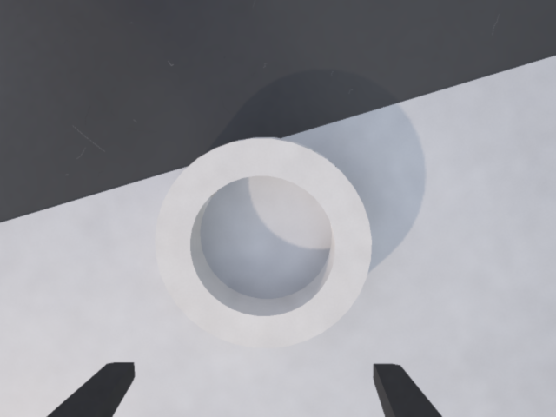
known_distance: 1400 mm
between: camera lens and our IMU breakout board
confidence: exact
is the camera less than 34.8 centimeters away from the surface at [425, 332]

Yes.

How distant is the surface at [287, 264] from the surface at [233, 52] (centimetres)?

Just about 12.2 centimeters.

